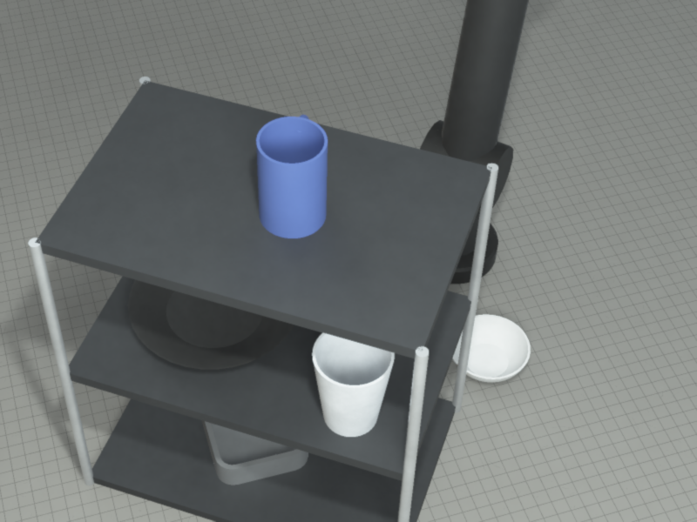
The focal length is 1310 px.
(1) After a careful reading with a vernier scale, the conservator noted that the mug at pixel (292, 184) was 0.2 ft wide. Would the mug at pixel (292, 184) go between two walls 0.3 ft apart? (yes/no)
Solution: yes
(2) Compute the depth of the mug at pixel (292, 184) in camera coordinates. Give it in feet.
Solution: 3.8 ft from the camera.
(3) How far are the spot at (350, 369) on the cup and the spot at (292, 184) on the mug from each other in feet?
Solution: I get 0.8 ft.
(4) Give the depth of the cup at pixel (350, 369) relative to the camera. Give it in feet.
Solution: 4.3 ft from the camera.
